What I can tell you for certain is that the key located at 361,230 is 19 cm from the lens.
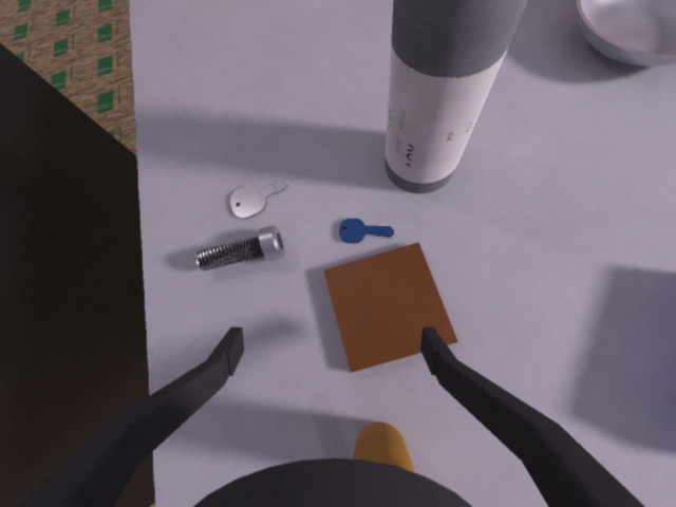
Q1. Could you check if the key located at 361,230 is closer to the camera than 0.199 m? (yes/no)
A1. Yes

